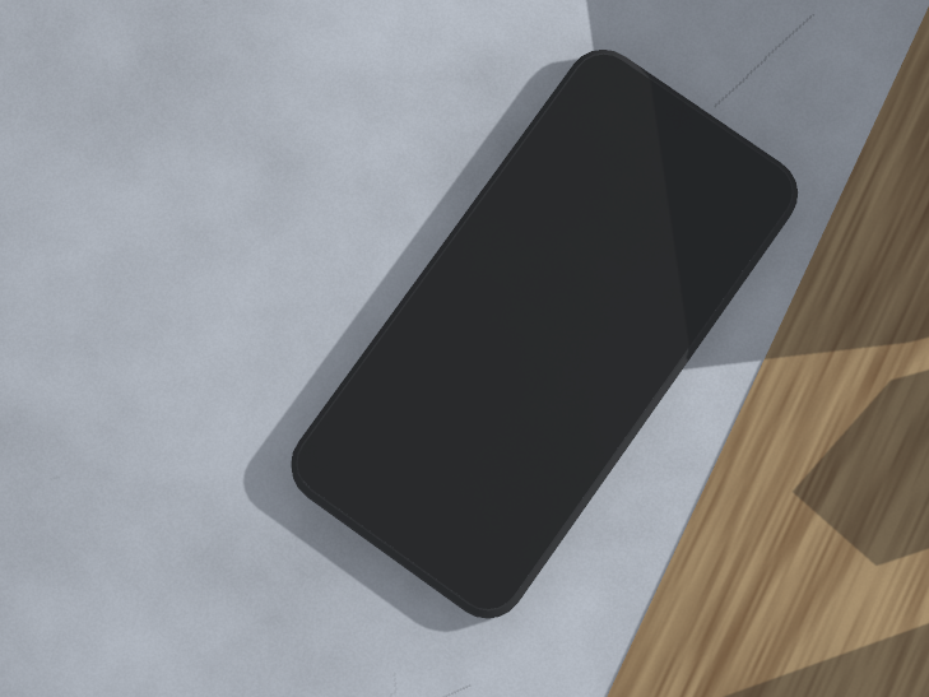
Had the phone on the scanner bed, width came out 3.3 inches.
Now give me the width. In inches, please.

3.3 inches

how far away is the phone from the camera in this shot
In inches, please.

42.7 inches

